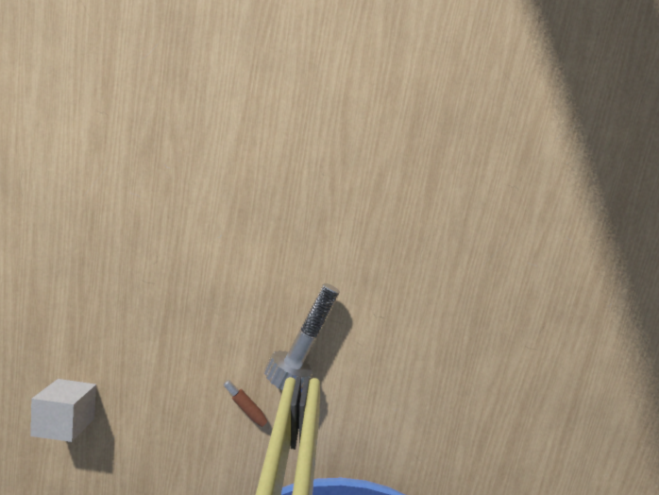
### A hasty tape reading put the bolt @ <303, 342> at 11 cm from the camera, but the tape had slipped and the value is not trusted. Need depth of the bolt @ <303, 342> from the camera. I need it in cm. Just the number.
27

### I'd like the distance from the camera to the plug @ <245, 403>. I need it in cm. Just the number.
29

